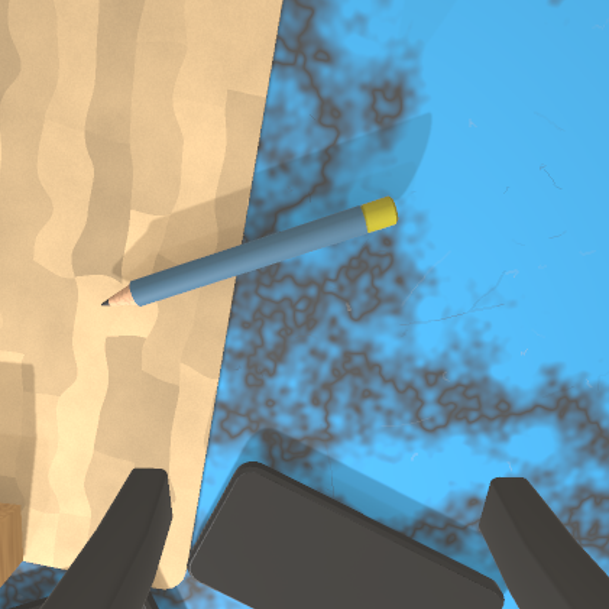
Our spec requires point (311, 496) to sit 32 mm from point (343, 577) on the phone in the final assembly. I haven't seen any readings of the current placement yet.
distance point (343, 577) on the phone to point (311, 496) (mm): 44
